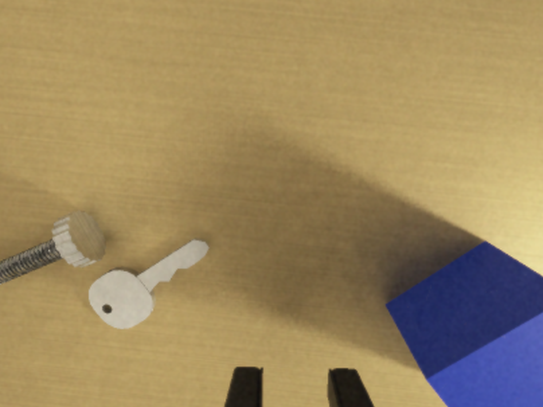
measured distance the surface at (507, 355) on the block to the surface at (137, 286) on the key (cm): 12.1
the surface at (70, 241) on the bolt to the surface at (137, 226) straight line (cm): 2.4
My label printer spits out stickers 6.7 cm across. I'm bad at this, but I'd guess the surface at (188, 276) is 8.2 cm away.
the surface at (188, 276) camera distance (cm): 14.3
